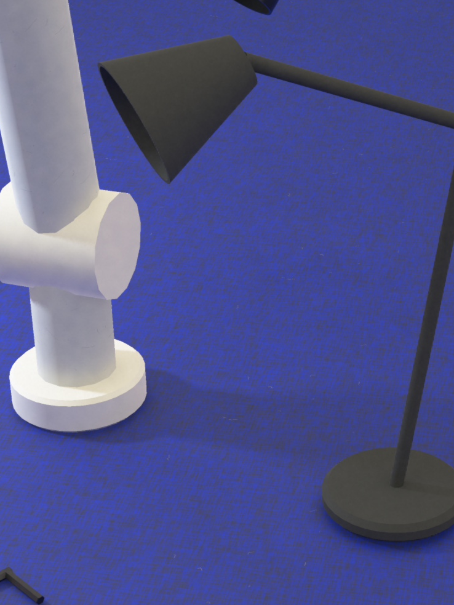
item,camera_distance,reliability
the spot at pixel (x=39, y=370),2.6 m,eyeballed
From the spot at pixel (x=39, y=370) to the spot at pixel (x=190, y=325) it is 0.2 m.
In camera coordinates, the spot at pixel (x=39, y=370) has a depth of 1.5 m.
